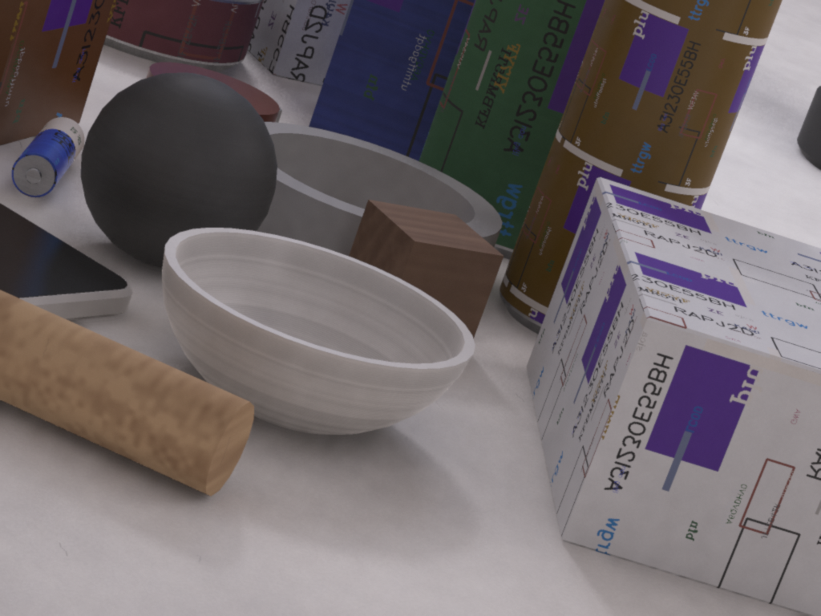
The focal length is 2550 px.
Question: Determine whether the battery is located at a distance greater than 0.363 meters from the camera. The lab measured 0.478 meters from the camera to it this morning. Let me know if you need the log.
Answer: yes

